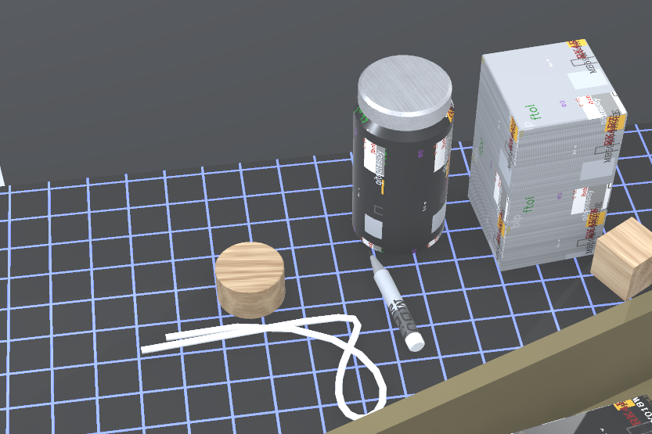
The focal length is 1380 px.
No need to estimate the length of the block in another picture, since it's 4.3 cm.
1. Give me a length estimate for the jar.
~13.1 cm.
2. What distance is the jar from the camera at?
~83.3 cm.
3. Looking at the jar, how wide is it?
~5.9 cm.
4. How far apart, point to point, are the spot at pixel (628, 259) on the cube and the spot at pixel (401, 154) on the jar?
~16 cm.
